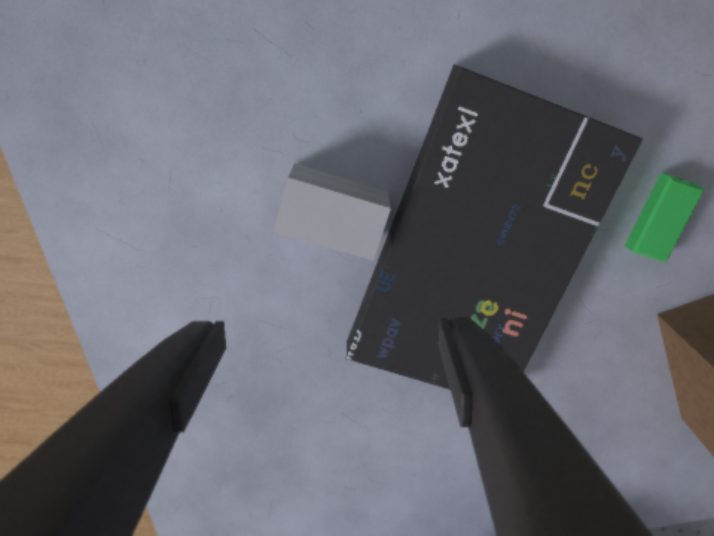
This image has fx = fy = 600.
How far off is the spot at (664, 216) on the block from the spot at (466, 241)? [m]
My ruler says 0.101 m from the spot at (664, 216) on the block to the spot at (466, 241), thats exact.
0.101
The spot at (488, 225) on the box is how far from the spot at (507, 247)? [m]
0.015
